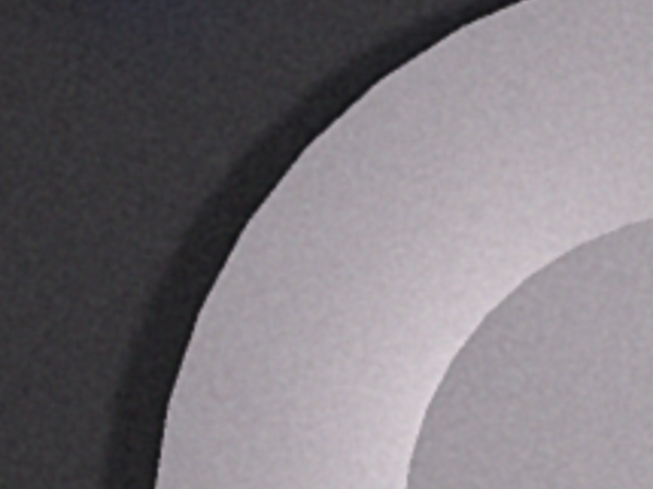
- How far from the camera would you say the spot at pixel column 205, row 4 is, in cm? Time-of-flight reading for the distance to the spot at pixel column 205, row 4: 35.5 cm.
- It's 35.5 cm away.
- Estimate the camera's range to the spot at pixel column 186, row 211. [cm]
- The depth is 34.2 cm.
